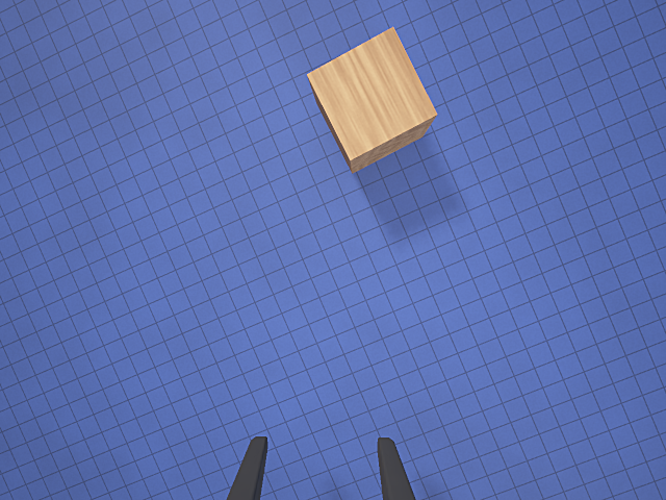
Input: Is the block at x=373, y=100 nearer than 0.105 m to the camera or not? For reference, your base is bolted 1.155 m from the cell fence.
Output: Nope
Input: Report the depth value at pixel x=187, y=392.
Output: 0.173 m
